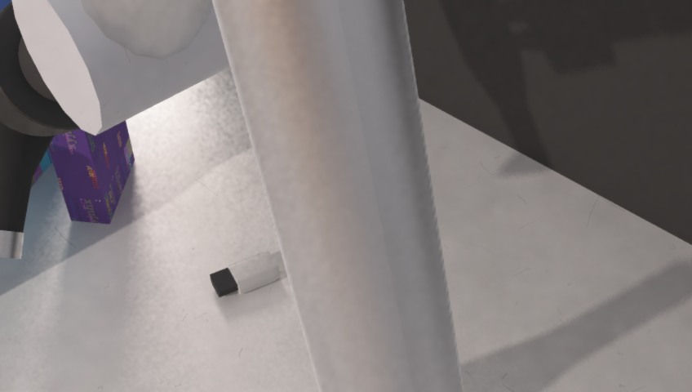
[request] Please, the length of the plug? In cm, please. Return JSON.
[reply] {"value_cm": 5.9}
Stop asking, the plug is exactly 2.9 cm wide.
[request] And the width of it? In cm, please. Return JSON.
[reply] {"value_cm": 2.9}
